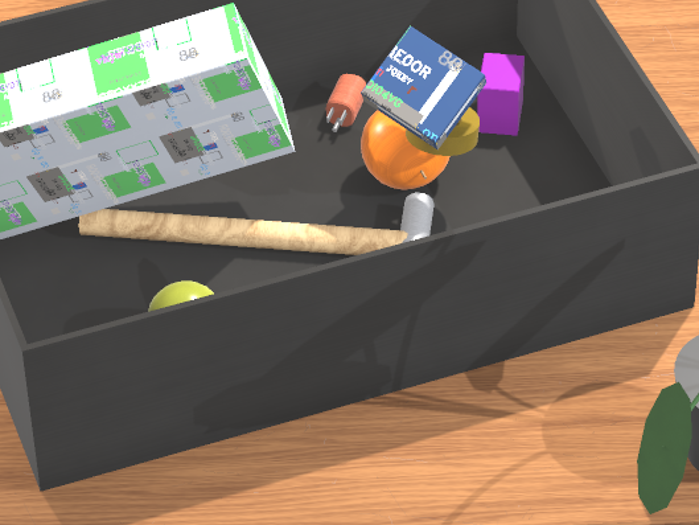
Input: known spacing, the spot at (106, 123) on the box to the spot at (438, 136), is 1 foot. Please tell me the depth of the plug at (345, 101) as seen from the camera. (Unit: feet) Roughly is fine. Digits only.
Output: 10
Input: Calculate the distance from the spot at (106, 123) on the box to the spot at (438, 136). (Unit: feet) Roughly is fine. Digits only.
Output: 1
